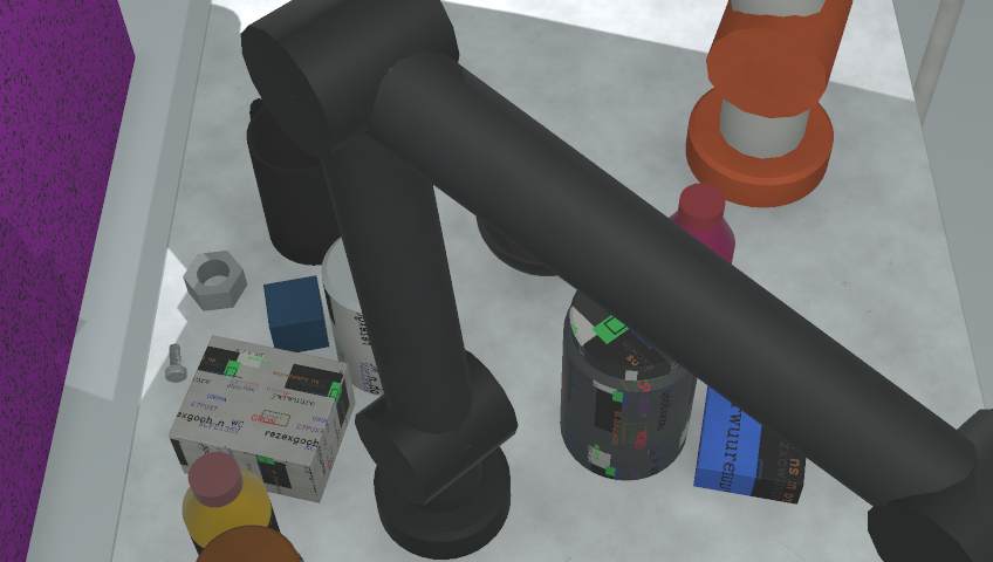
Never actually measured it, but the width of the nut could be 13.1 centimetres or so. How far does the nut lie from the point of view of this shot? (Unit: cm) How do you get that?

Real span: about 4.3 cm
Endpoints: (186, 284), (245, 276)
Apparent span = sqrt((245 - 186)^2 + (284 - 276)^2) = 60 px
Focal length: about 1420 px
Depth = focal length * real span / apparent span = 1420 * 4.3 / 60 = 101.8 cm
